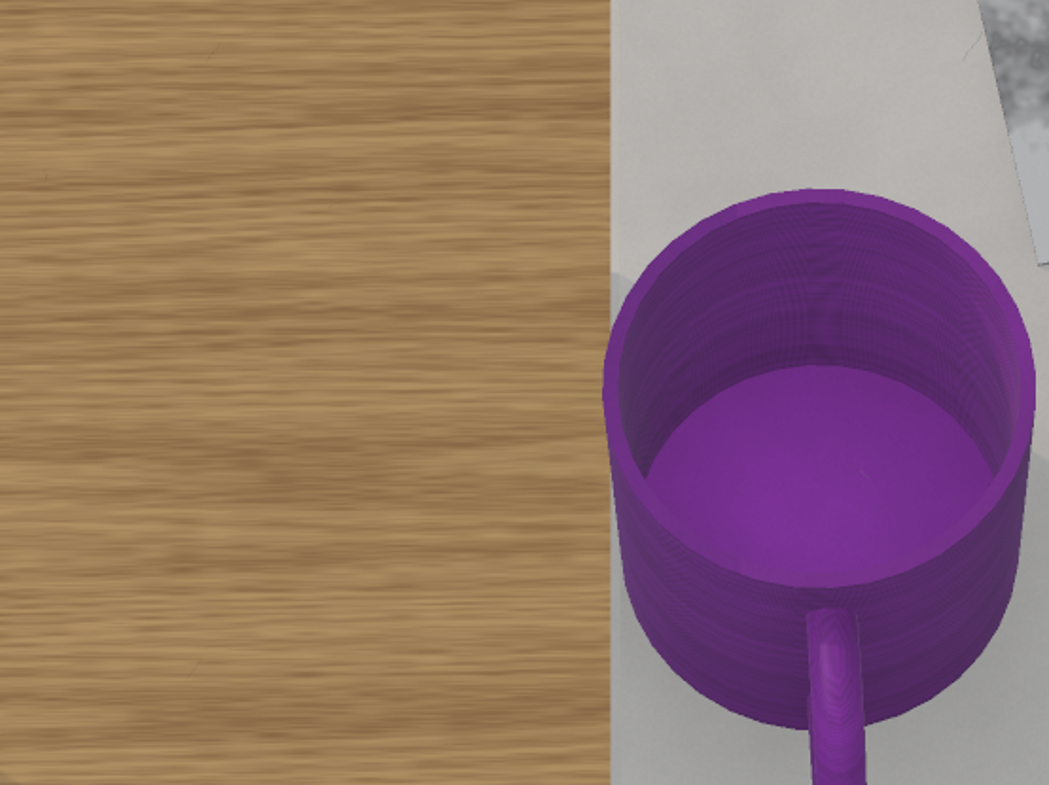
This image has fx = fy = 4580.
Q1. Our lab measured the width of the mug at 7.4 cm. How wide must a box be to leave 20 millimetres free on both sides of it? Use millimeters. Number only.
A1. 114

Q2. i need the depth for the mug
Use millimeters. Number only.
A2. 858

